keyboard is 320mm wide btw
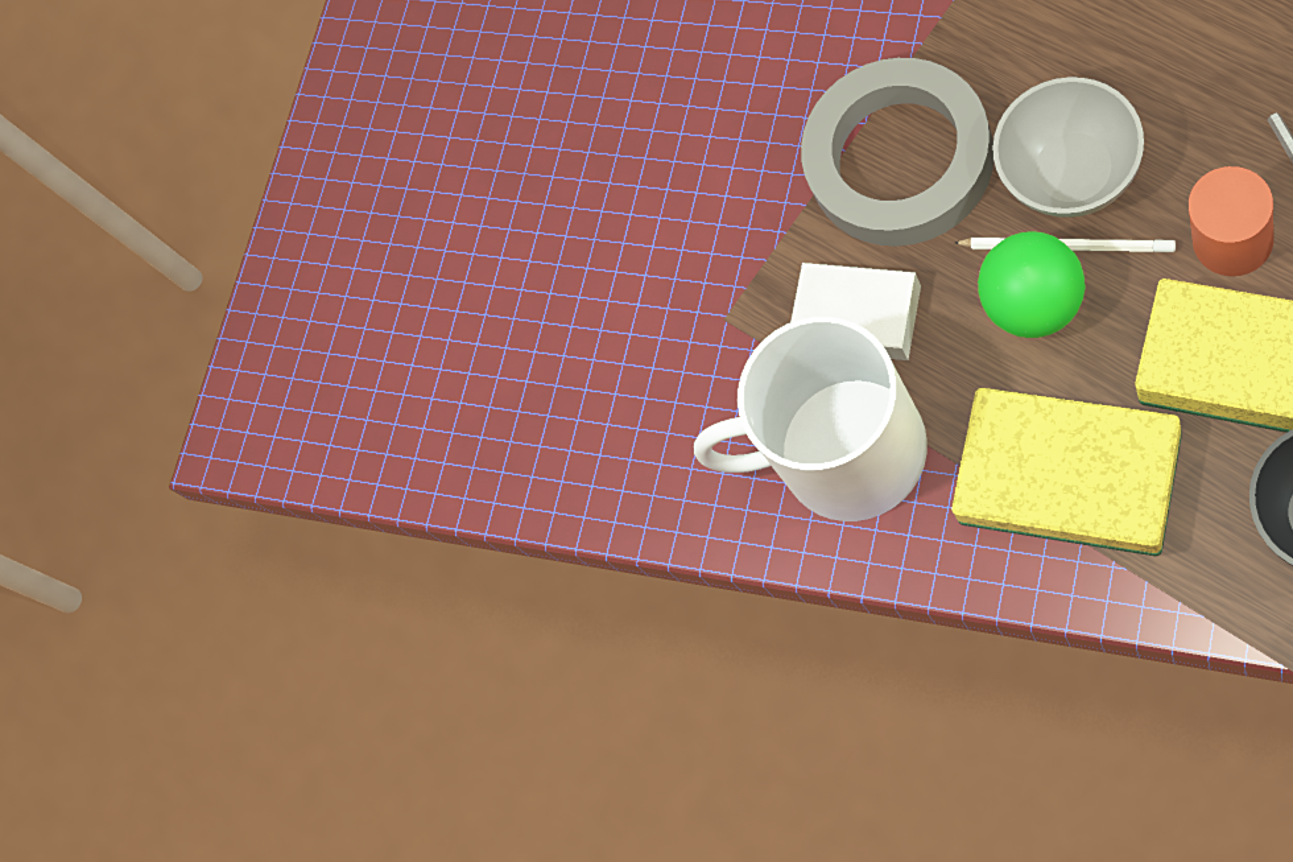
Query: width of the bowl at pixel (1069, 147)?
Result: 85mm.
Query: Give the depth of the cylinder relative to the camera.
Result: 1140mm.
